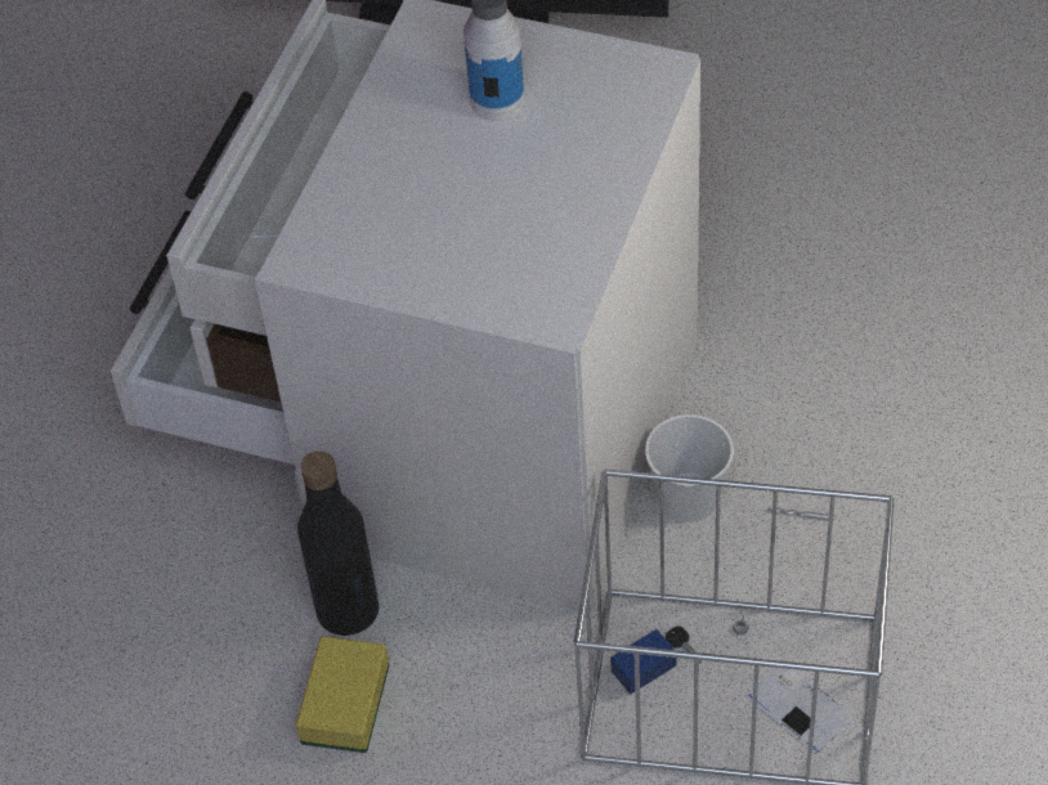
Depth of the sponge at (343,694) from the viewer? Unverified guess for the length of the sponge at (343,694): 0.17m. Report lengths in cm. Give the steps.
Actual span ≈ 10.2 cm
Edge pixels: (329, 748), (356, 641)
Span in the image = √((356 − 329)² + (748 − 641)²) = 110 px
Focal length ≈ 2320 px
Distance = focal length × actual span ÷ span in the image = 2320 × 10.2 ÷ 110 = 215.1 cm
